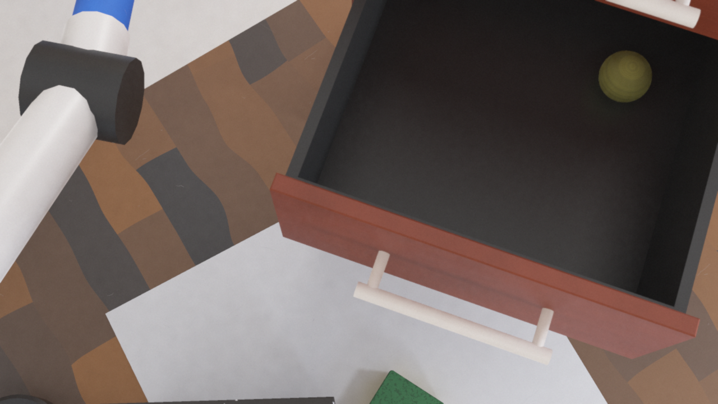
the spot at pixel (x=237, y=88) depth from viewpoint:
41.8in
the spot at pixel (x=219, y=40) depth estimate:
69.7in
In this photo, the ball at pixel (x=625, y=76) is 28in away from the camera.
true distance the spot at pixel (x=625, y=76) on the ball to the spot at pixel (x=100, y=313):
23.6in
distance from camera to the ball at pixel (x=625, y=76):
28in
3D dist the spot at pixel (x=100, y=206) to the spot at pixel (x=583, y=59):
21.9in
